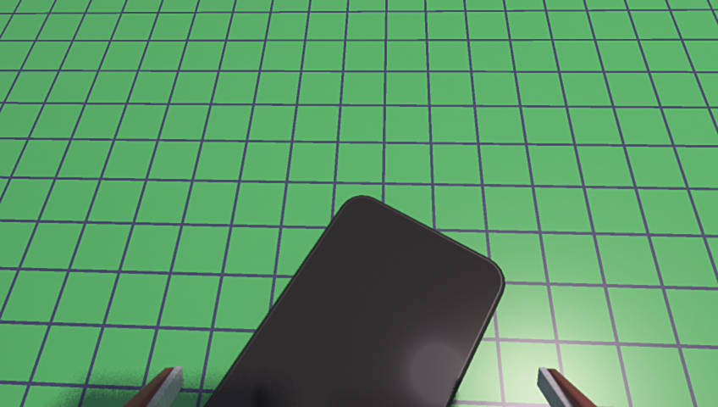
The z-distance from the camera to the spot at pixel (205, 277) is 167 mm.
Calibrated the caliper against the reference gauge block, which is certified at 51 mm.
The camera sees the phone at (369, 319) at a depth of 149 mm.
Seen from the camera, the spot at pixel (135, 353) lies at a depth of 155 mm.
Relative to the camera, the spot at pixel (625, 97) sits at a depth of 196 mm.
